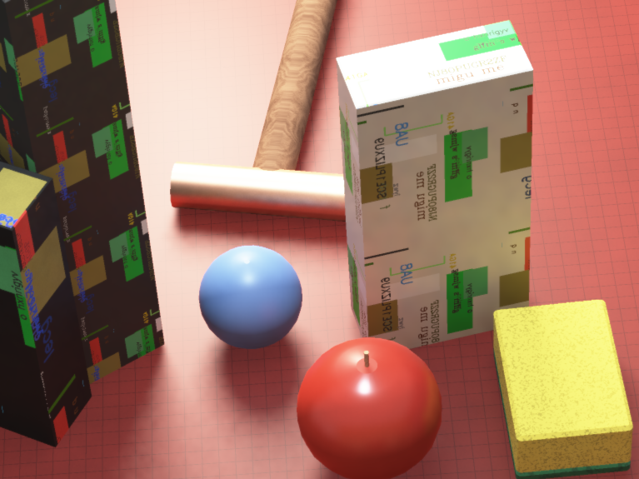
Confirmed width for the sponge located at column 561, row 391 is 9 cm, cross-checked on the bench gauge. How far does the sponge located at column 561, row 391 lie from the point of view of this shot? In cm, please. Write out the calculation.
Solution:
Physical span: about 9.0 cm (your figure)
Edges: (501, 401), (621, 379)
Span in the image = sqrt((621 - 501)^2 + (401 - 379)^2) = 122 px
Focal length: about 2530 px
Distance from the camera = focal length * physical span / span in the image = 2530 * 9.0 / 122 = 186.6 cm
